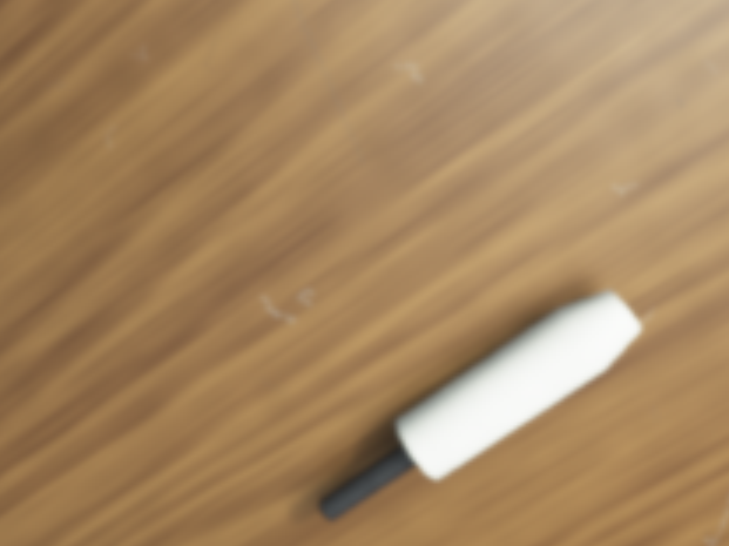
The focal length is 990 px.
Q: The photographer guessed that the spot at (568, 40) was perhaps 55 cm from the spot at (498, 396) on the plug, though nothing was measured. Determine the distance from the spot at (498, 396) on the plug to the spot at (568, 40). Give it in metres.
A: 0.048
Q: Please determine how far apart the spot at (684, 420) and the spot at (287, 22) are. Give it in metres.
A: 0.086
